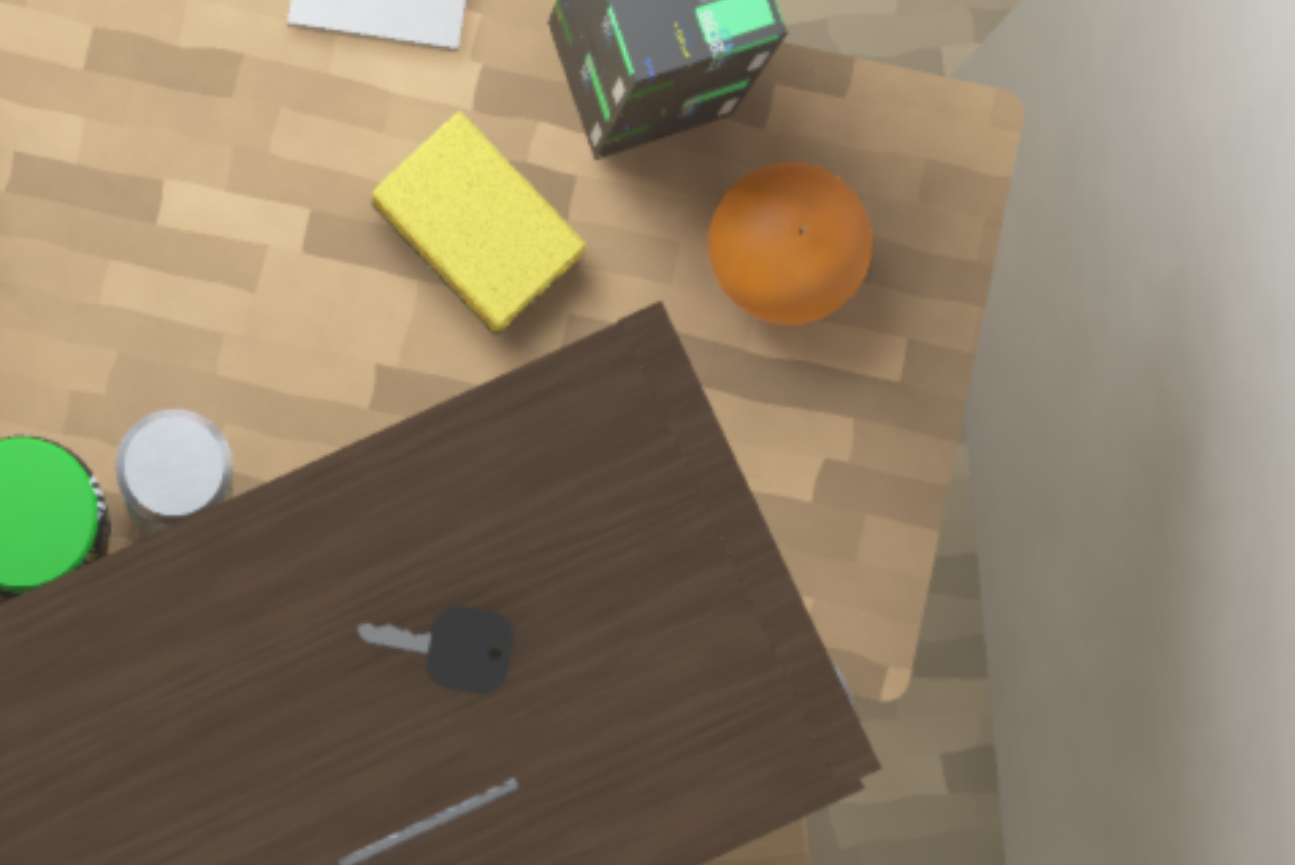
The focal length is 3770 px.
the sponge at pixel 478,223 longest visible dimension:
9.1 cm
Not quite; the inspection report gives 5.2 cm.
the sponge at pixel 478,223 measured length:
5.2 cm
